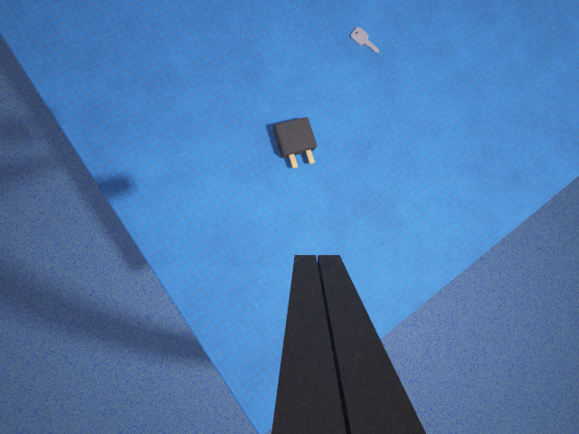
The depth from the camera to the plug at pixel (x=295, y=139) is 319 mm.
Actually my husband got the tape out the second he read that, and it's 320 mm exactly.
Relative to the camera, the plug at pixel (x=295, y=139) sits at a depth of 320 mm.
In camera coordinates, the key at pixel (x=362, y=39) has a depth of 369 mm.
